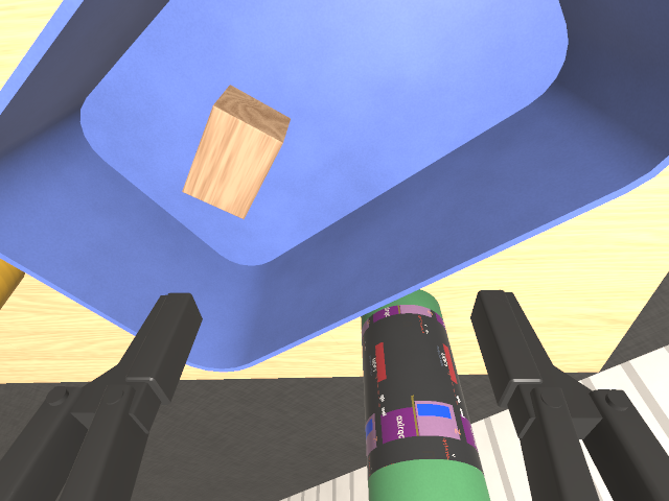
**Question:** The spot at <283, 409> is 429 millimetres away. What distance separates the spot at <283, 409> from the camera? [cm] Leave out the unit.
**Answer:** 42.9

